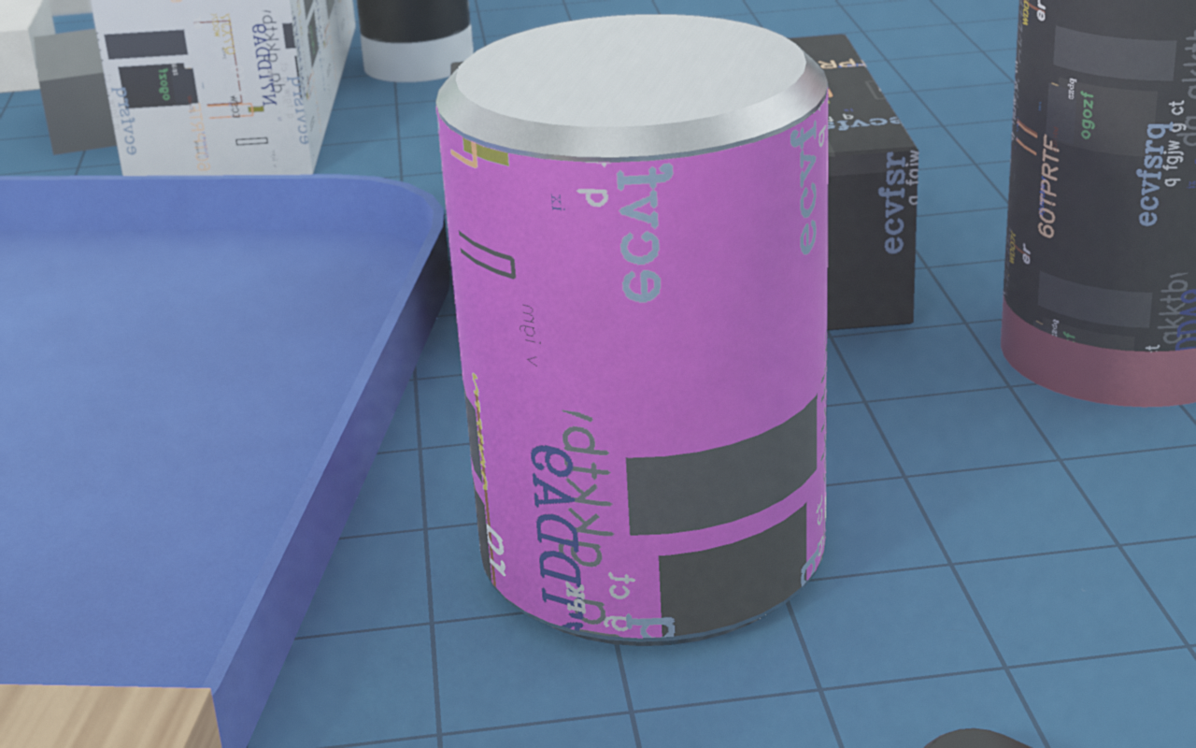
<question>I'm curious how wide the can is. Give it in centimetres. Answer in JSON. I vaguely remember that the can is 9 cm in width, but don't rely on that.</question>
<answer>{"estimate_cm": 7}</answer>
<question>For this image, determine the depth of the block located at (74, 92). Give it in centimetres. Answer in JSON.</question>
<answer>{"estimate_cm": 63}</answer>
